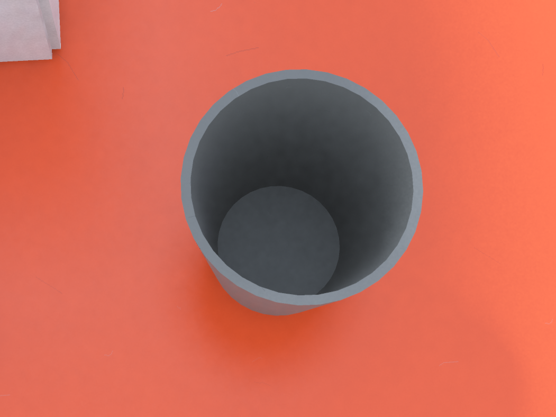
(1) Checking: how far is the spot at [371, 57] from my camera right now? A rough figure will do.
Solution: about 50 centimetres
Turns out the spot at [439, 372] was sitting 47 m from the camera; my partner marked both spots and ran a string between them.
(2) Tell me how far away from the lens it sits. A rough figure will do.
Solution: Roughly 47 centimetres. The 47 m figure must have the wrong number or unit.
